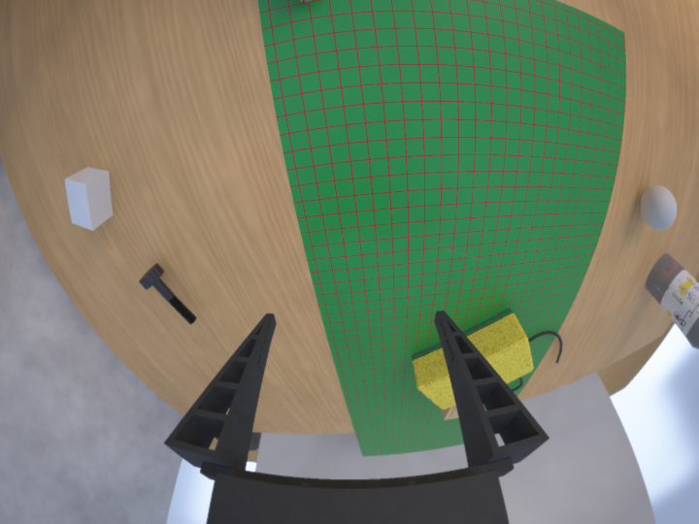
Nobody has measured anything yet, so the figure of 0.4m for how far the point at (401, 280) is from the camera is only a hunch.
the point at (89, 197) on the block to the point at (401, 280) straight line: 0.25m.
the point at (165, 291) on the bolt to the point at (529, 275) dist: 0.32m.
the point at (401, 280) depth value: 0.21m.
